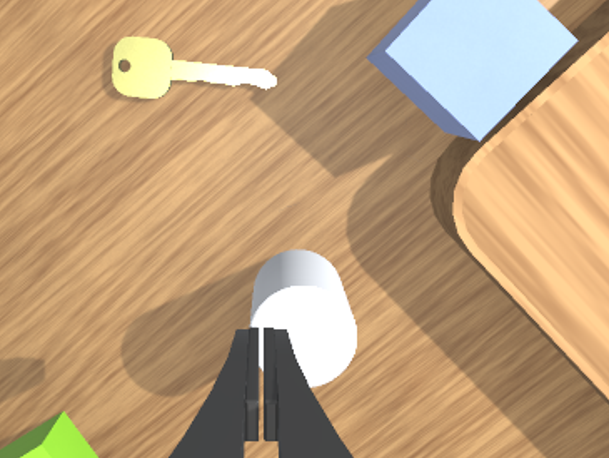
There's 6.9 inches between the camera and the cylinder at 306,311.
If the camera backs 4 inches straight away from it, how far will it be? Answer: 10.9 inches
